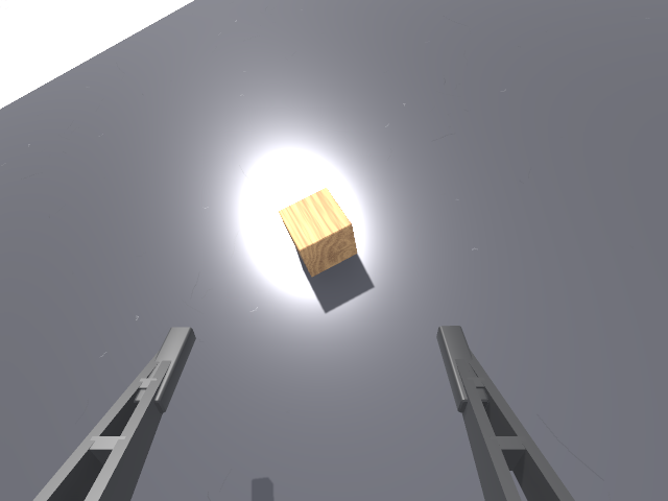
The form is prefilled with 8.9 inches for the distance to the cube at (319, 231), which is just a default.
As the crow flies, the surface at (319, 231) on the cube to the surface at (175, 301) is 4.1 inches.
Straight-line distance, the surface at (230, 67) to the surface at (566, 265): 13.2 inches.
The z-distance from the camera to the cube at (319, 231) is 7.6 inches.
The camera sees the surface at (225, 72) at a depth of 13.6 inches.
